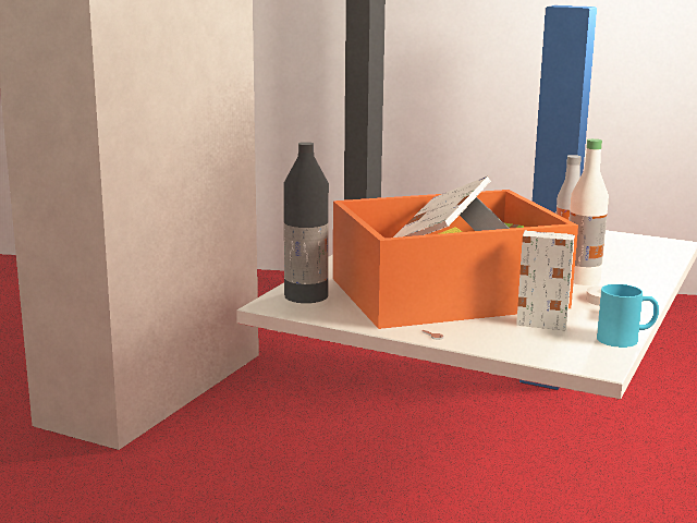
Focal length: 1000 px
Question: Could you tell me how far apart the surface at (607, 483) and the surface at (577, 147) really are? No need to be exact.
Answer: 1 meter

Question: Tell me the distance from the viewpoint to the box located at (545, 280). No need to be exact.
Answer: 1.8 meters

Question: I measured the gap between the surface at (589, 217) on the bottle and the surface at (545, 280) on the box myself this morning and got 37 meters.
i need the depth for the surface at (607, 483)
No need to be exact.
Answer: 2.8 meters

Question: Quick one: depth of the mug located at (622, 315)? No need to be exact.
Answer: 1.8 meters

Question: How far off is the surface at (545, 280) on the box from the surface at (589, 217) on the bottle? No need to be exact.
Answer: 37 meters can't be right. It looks like about 0.3 meters.

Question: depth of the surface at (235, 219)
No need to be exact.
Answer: 3.4 meters

